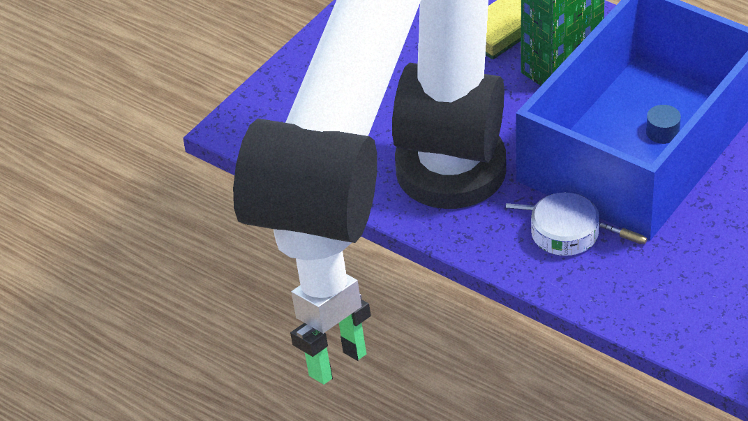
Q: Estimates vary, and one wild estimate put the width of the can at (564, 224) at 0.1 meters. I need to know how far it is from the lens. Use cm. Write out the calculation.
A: True span ≈ 8.3 cm
Edges: (531, 224), (598, 224)
Span in the image = 598 - 531 = 67 px
Focal length ≈ 2030 px
Depth = focal length * true span / span in the image = 2030 * 8.3 / 67 = 251.5 cm
